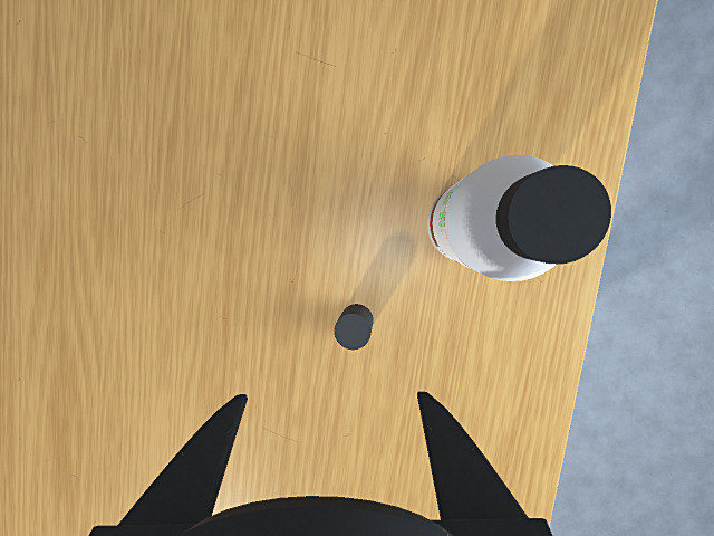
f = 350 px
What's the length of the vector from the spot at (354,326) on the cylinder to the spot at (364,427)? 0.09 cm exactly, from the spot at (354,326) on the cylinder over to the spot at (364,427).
That 0.09 cm doesn't fit this picture. I'd estimate 0.09 metres.

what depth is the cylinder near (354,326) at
0.222 metres

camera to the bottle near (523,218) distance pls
0.107 metres

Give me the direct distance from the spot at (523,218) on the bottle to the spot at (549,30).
0.188 metres

